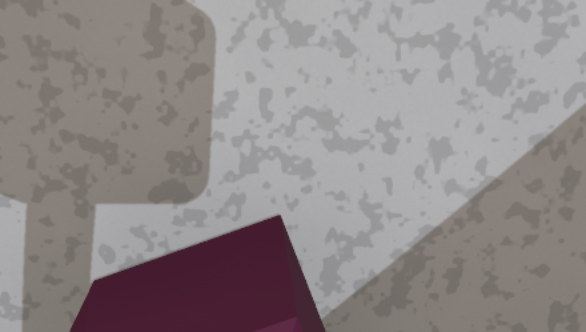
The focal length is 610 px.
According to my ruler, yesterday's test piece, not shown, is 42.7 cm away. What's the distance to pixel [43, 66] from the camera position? around 13 cm
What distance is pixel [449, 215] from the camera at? around 14.8 cm
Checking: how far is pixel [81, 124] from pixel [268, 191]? around 4.5 cm
